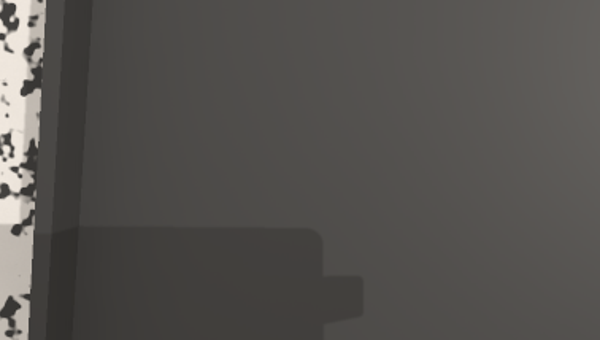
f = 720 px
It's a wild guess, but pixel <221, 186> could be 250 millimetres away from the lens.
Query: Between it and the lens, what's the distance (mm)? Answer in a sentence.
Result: Measured from the camera, pixel <221, 186> is 247 millimetres away.
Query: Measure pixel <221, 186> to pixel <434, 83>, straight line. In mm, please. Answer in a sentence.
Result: From pixel <221, 186> to pixel <434, 83> it is 79 millimetres.
